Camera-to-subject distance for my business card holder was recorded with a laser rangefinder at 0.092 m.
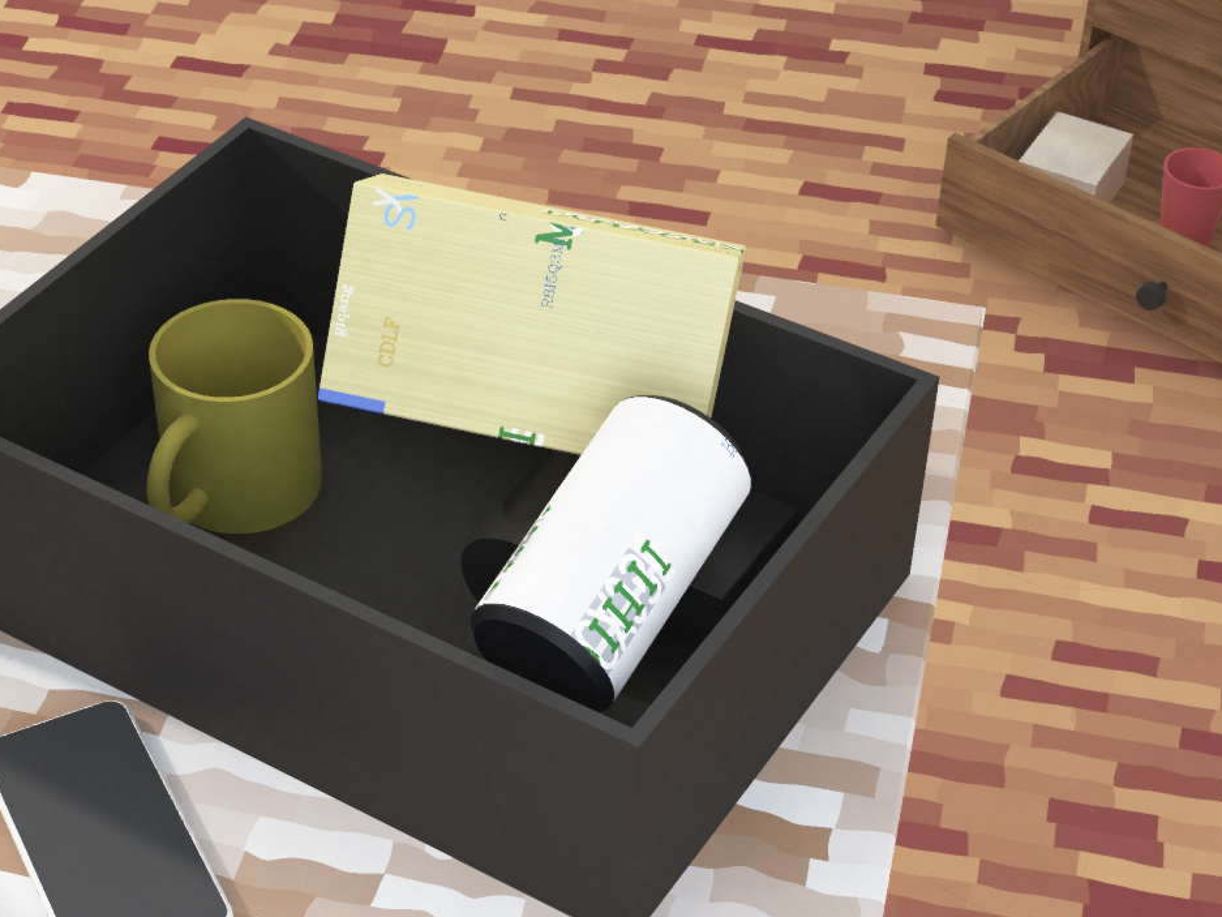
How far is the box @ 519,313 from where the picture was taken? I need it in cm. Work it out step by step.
Actual size ≈ 10.0 cm
Edge pixels: (505, 438), (551, 208)
Size in pixels = √((551 − 505)² + (438 − 208)²) = 235 px
Focal length ≈ 2510 px
Depth = focal length × actual size / size in pixels = 2510 × 10.0 / 235 = 106.8 cm
